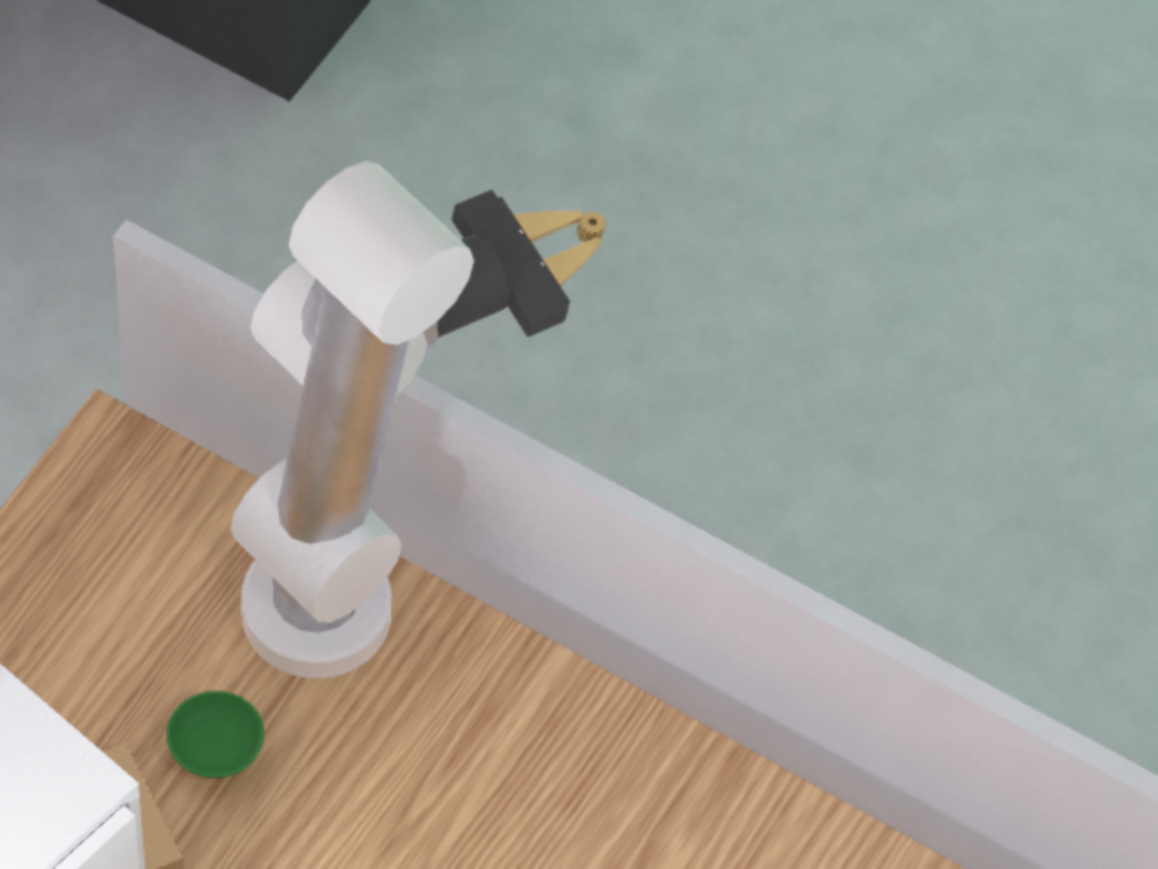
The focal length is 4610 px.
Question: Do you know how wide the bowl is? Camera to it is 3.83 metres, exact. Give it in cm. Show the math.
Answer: Depth ~ 383.0 cm (given)
Edge pixels: (167, 734), (263, 734)
Span in pixels = 263 - 167 = 96 px
Actual span = depth * span in pixels / focal length = 383.0 * 96 / 4610 = 8.0 cm
